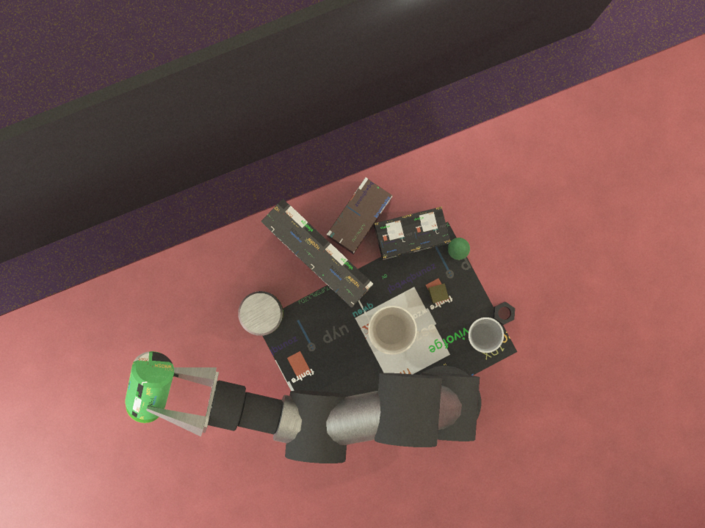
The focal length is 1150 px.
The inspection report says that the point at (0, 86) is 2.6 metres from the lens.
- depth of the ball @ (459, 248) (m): 1.9
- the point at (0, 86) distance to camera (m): 2.6
